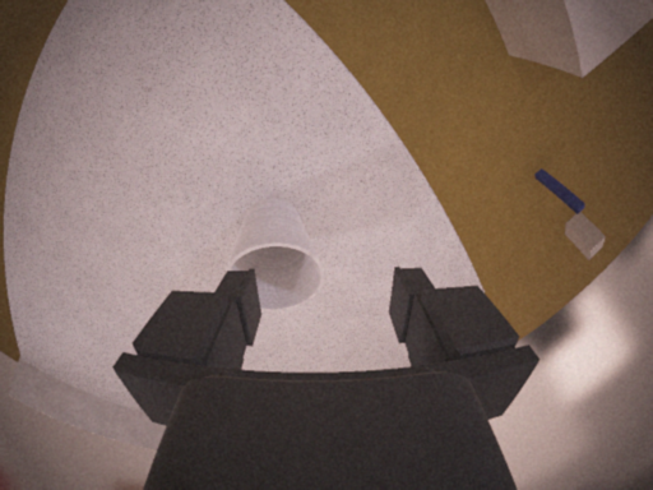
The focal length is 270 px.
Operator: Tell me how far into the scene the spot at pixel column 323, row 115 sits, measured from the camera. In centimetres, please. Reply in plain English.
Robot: It's roughly 22 cm from the lens.
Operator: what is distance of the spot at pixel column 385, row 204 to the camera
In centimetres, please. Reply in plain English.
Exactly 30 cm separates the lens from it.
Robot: That's given as 30 cm.
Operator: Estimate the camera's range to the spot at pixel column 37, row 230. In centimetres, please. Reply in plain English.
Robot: The camera is 21.2 cm from the spot at pixel column 37, row 230.
